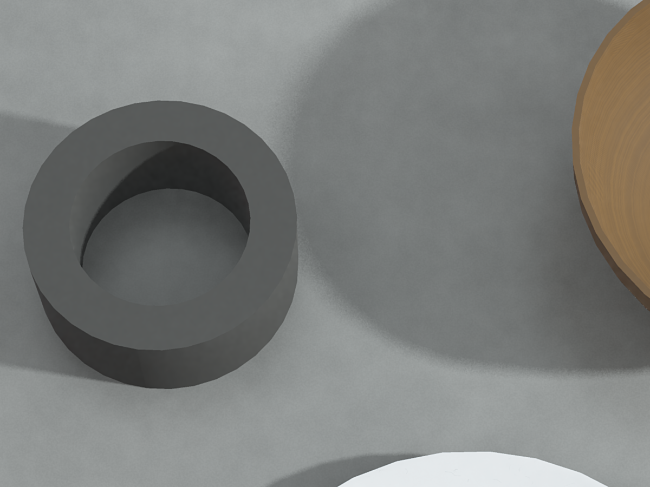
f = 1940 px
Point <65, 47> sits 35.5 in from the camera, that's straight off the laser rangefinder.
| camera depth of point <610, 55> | 32.8 in |
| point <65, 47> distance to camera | 35.5 in |
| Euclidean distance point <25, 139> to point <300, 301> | 5.8 in |
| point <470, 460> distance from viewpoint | 31.6 in |
